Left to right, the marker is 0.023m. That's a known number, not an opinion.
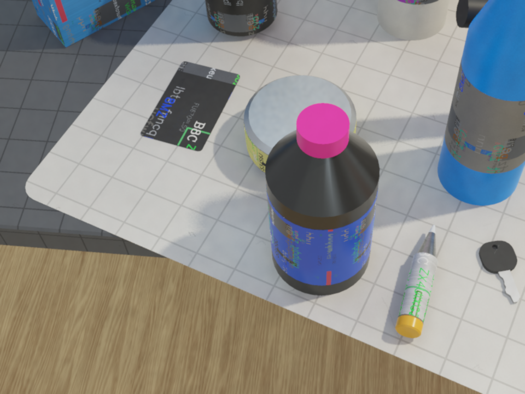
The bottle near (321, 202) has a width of 0.092m.
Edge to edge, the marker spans 0.023m.
